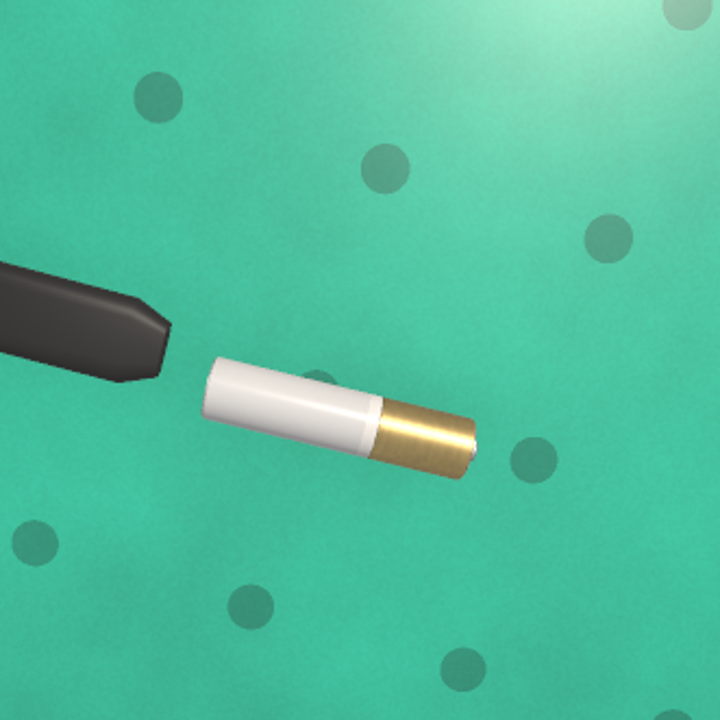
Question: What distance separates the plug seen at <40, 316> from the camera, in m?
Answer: 0.131 m

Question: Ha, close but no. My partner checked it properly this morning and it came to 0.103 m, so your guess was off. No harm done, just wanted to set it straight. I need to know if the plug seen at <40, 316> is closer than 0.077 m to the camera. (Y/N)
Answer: N

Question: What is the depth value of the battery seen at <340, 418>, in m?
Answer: 0.104 m

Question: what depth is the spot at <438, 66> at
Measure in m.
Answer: 0.111 m

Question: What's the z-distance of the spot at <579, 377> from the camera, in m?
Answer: 0.114 m

